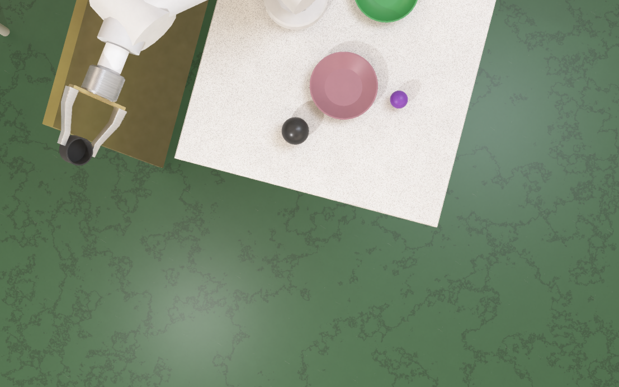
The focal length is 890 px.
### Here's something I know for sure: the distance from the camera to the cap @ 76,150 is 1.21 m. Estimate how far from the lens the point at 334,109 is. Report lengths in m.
1.43

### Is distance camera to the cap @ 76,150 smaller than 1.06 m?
No

